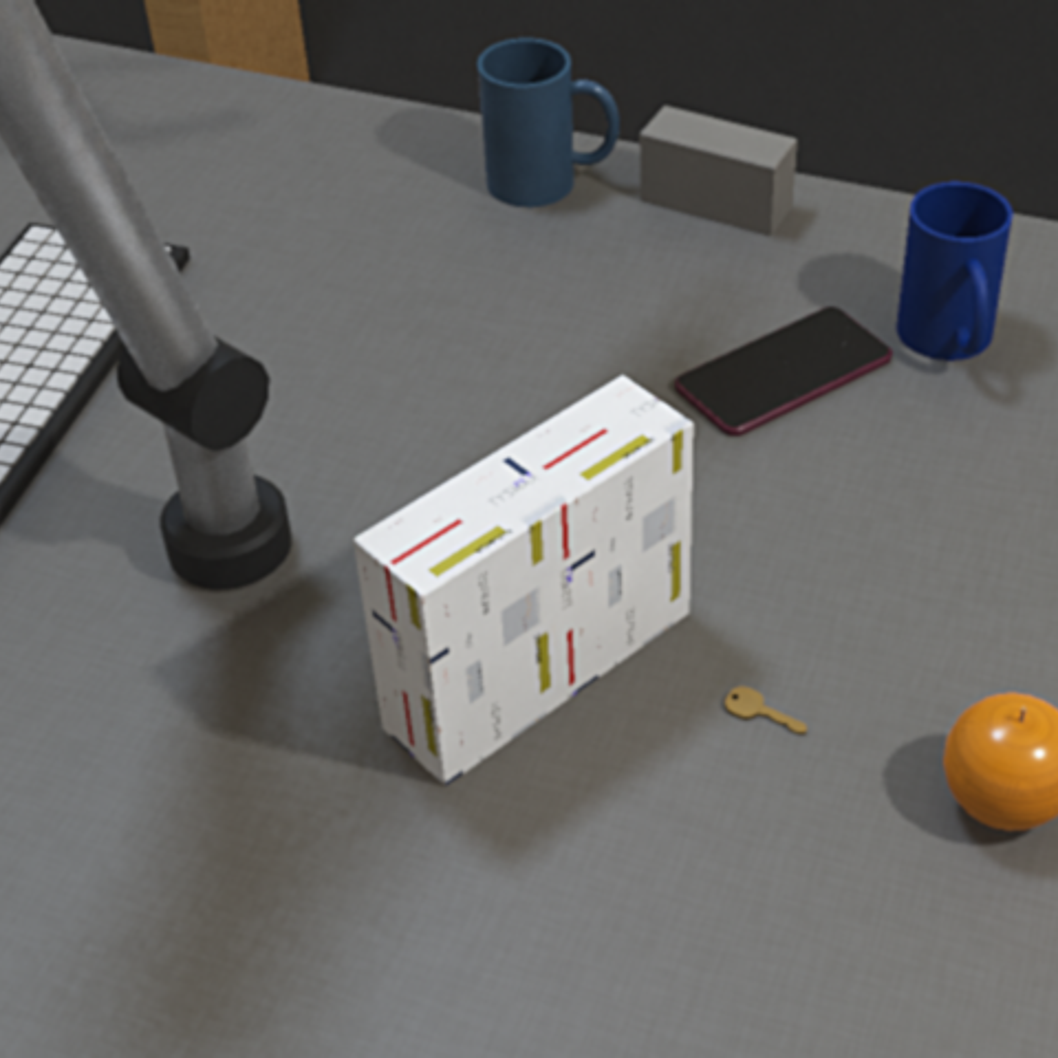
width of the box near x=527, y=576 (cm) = 21
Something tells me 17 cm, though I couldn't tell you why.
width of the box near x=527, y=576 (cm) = 21
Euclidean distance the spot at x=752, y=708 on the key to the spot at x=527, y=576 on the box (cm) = 17
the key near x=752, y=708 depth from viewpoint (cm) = 107
